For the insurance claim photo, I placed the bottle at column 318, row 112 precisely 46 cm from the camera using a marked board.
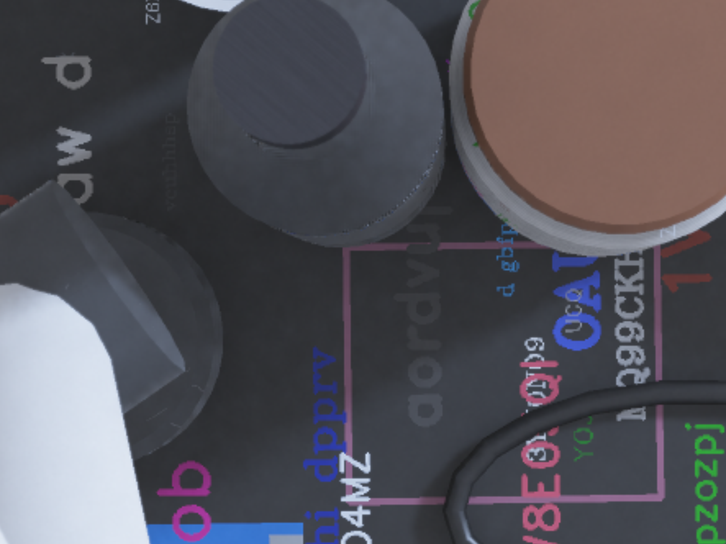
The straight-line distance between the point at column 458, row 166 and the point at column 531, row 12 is 11 cm.
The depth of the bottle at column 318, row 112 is 46 cm.
